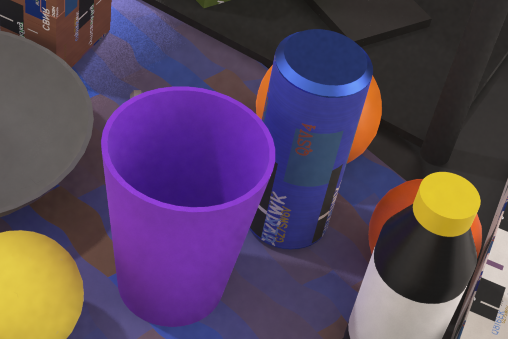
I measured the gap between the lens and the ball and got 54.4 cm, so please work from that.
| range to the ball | 54.4 cm |
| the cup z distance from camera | 62.9 cm |
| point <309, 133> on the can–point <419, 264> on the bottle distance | 10.7 cm |
